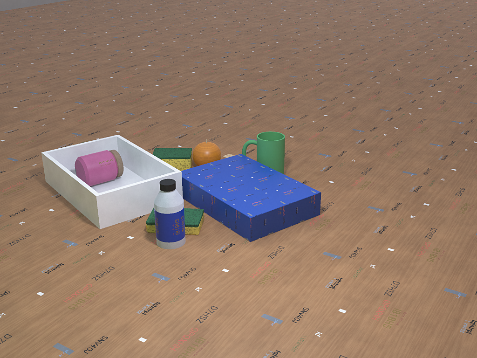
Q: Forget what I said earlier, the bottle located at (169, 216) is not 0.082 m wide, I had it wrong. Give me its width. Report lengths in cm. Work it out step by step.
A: Distance ≈ 114.7 cm
Edge pixels: (154, 214), (184, 213)
Size in pixels = √((184 - 154)² + (214 - 213)²) = 30 px
Focal length ≈ 610 px
Actual size = distance × size in pixels / focal length = 114.7 × 30 / 610 = 5.6 cm
